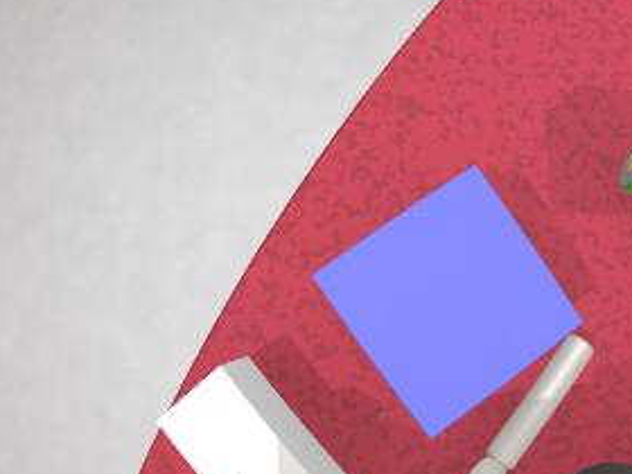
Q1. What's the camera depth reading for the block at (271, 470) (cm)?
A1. It's roughly 14.7 cm from the lens.

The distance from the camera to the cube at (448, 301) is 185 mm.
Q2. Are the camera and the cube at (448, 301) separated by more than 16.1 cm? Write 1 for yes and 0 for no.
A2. 1

